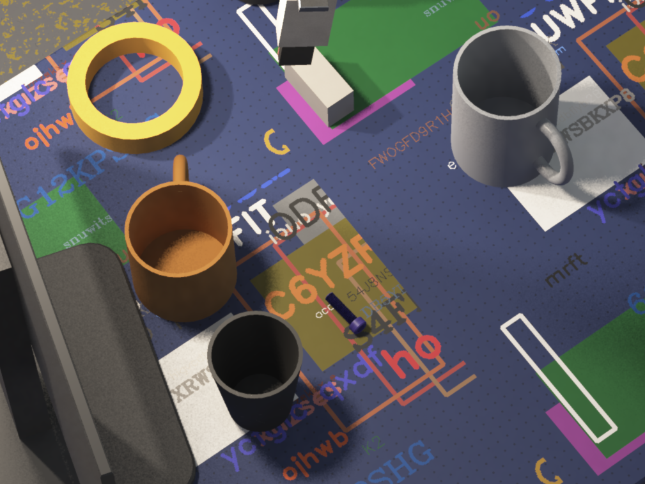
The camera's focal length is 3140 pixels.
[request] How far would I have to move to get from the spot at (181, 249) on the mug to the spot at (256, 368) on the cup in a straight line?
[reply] 0.12m
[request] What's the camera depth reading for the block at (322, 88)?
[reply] 2.4m
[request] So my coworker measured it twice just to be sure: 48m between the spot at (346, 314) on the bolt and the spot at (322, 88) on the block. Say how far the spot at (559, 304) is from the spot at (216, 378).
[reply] 0.28m
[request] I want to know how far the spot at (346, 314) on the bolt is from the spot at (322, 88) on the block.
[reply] Roughly 0.18m. The 48m figure must have the wrong number or unit.
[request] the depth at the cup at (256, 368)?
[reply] 2.32m
